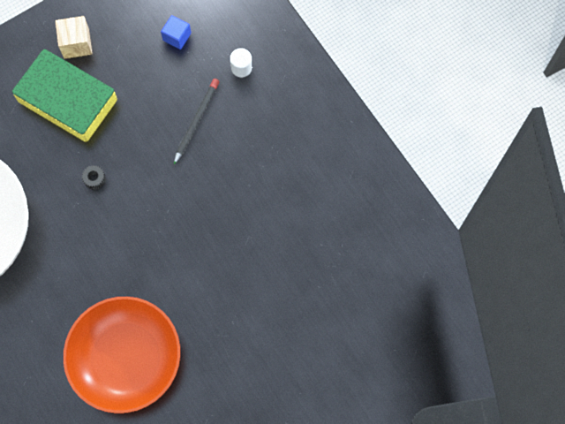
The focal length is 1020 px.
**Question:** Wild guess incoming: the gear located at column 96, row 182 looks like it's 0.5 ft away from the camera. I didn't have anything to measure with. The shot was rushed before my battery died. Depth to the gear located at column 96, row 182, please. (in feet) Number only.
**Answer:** 4.2

